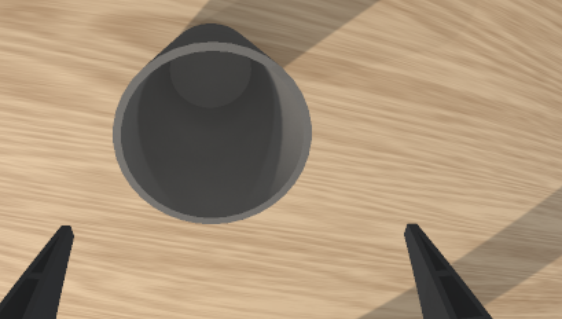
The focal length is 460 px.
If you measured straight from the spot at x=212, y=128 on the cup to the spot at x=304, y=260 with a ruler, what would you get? around 133 millimeters
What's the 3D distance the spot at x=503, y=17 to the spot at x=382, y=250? around 183 millimeters
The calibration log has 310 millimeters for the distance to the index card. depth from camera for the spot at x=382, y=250 around 327 millimeters
